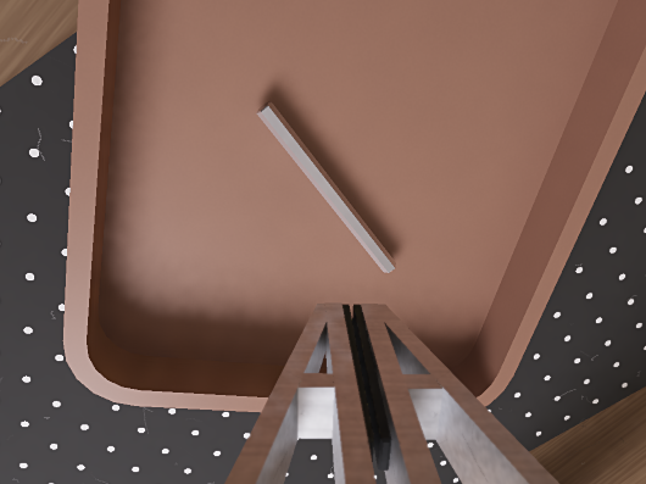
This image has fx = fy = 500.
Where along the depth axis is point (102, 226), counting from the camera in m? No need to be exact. 0.16 metres.
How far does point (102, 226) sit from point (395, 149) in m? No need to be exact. It's about 0.1 metres.
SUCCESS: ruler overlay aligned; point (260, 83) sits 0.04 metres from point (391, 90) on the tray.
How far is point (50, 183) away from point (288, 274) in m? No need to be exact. I get 0.08 metres.
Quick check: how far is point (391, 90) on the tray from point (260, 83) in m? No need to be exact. From what you told me, 0.04 metres.
